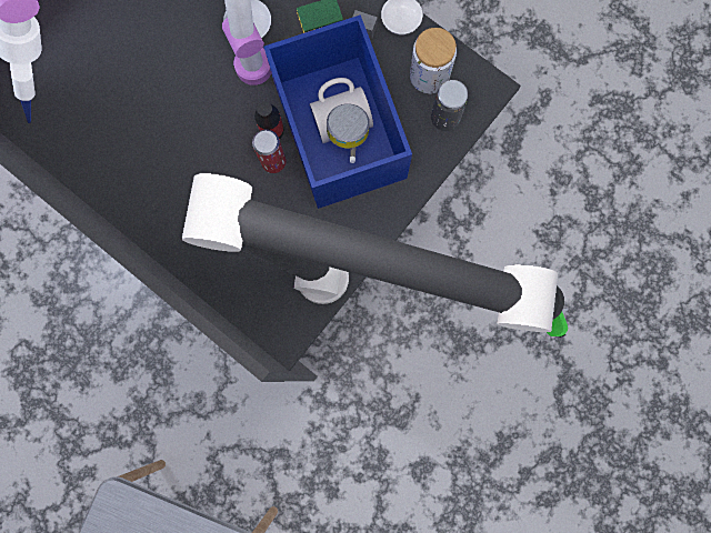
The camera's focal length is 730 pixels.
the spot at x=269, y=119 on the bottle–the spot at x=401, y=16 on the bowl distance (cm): 40
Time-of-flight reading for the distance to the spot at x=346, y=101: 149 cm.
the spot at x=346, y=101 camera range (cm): 149
